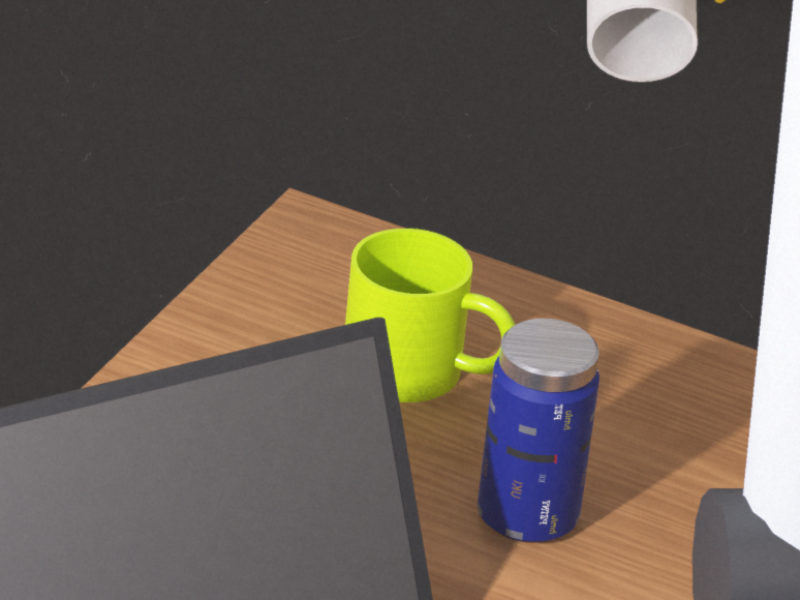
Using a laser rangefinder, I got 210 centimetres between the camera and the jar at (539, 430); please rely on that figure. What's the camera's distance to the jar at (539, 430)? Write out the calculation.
Depth = 210.0 cm (your figure)
No estimate is needed, so the answer is 210.0 cm.
